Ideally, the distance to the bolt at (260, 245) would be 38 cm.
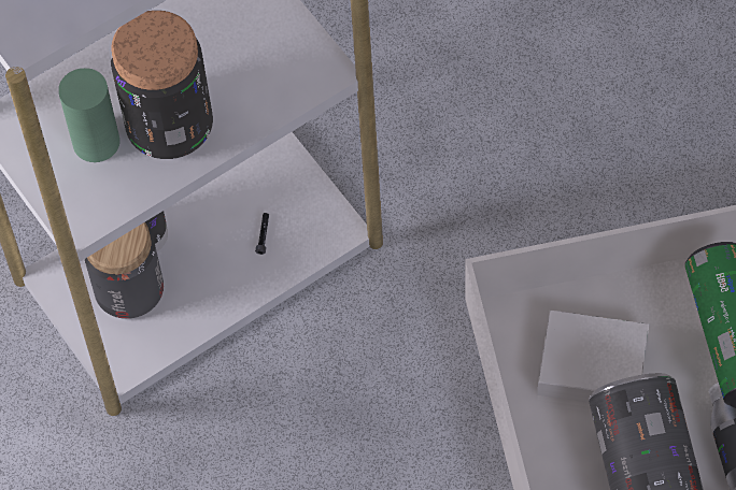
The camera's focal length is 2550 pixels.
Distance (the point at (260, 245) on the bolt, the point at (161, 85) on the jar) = 37 cm
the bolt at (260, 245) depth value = 224 cm
